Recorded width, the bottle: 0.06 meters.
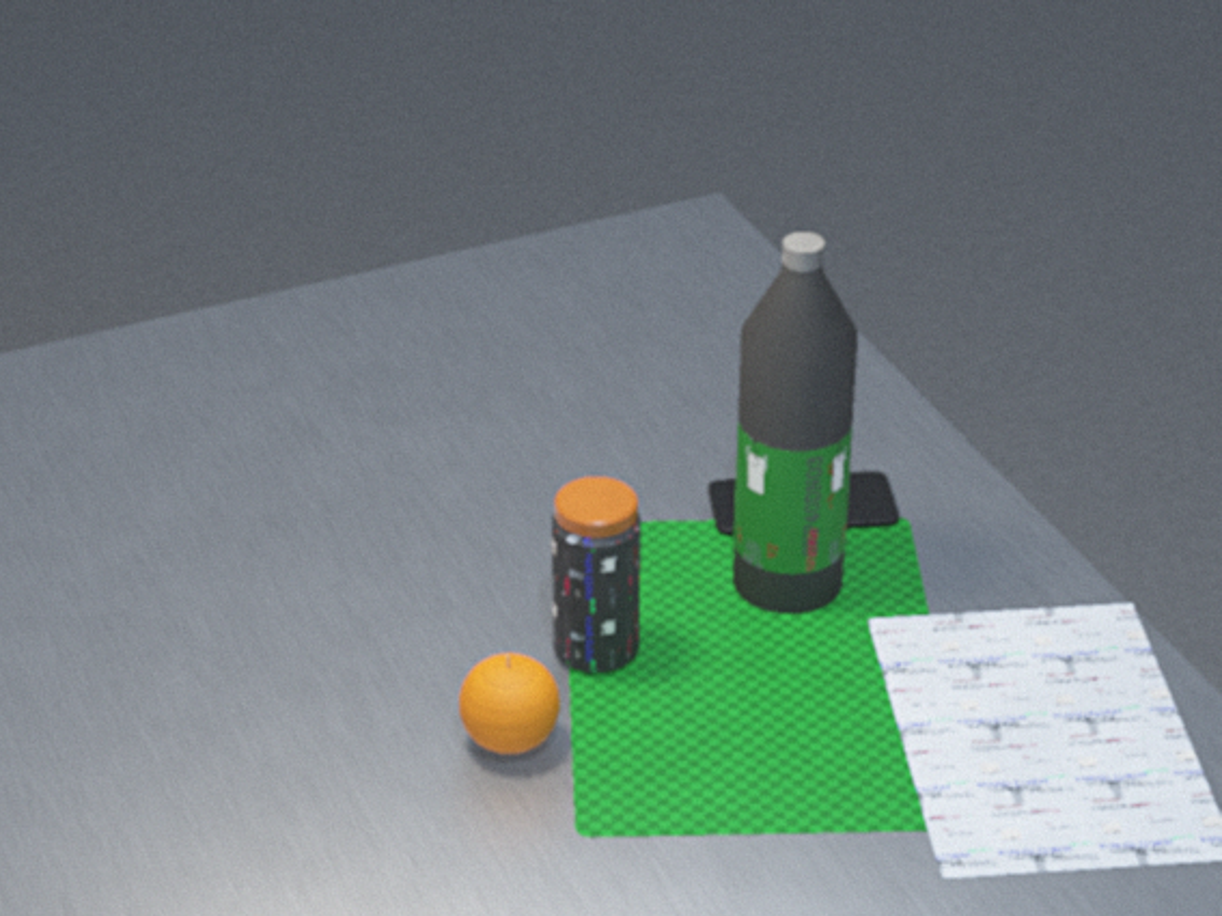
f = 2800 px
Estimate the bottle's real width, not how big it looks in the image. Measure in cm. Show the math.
Real size = 6.0 cm (from the question)
So the width is 6.0 cm.
